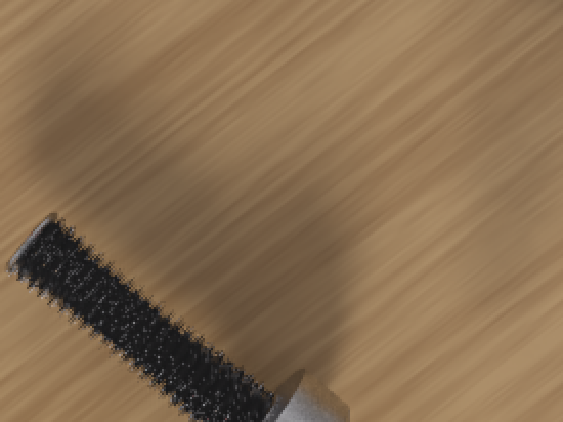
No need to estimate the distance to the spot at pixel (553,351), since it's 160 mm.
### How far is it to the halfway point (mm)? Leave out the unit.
80

